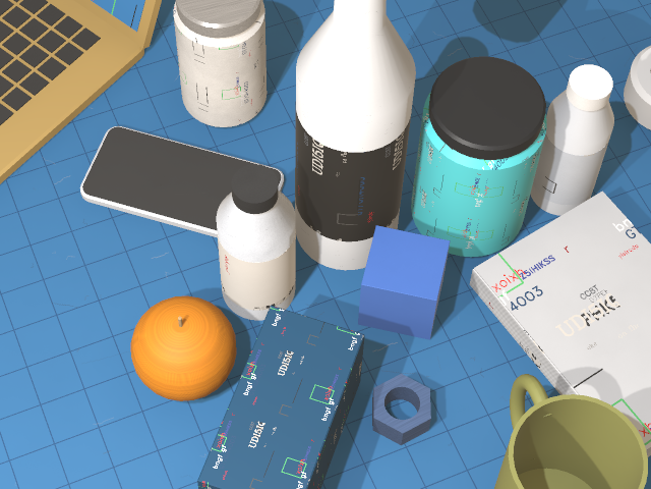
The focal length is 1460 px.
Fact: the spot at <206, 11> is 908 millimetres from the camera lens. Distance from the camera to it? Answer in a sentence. That's 908 millimetres.
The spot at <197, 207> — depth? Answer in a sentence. The camera is 954 millimetres from the spot at <197, 207>.
